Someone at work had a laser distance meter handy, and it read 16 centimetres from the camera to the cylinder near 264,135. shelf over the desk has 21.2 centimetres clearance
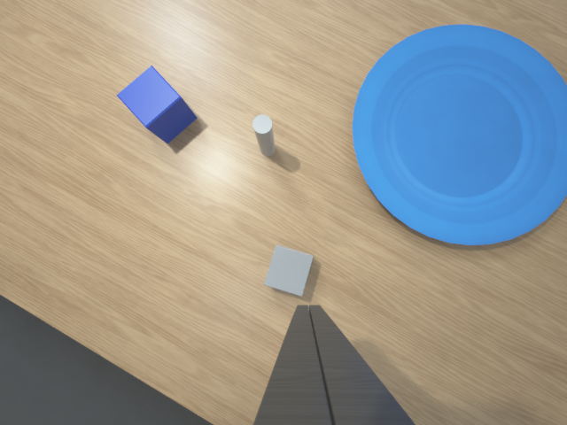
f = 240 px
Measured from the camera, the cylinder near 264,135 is 16 centimetres away.
